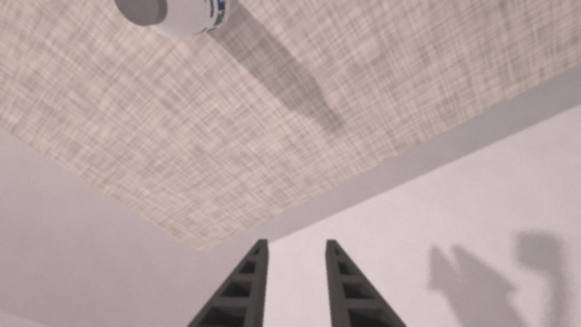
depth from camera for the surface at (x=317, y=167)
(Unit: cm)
40.3 cm.

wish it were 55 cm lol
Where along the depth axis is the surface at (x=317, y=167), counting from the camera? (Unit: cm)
40.3 cm.

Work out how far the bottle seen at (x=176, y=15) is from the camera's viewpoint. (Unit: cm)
17.6 cm.

